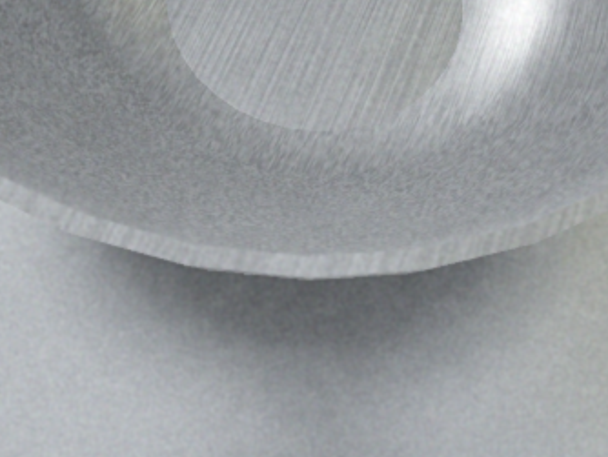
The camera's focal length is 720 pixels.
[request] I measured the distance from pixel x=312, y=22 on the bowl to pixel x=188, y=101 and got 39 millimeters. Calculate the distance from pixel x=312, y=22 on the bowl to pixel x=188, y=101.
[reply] 39 millimeters.
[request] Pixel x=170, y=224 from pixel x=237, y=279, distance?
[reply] 42 millimeters.
